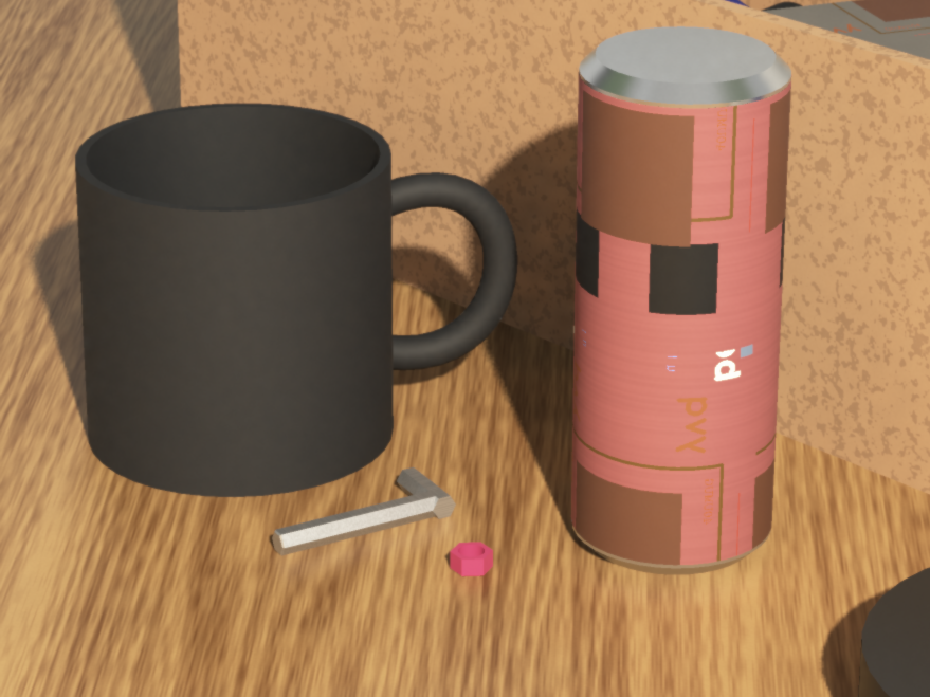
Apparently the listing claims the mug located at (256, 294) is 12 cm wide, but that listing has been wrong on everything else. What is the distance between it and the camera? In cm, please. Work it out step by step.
Real size: about 12.2 cm
Endpoints: (81, 307), (515, 286)
Apparent size = sqrt((515 - 81)^2 + (307 - 286)^2) = 435 px
Focal length: about 3170 px
Depth = focal length * real size / apparent size = 3170 * 12.2 / 435 = 88.9 cm
